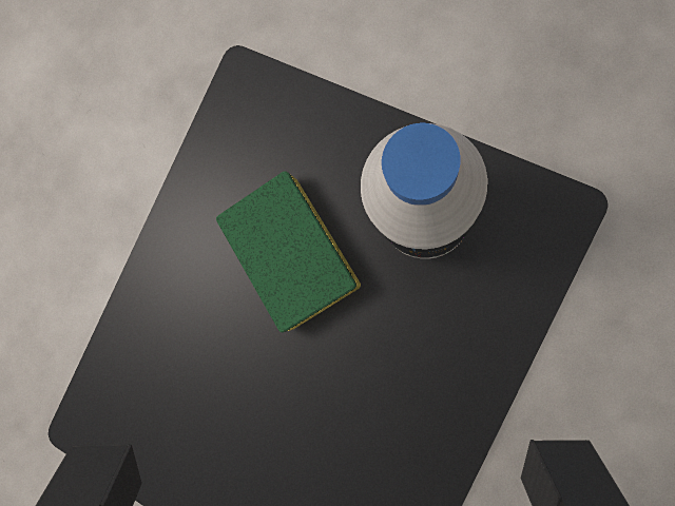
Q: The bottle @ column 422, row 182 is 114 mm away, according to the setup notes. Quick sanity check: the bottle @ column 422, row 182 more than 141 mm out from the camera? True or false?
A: false
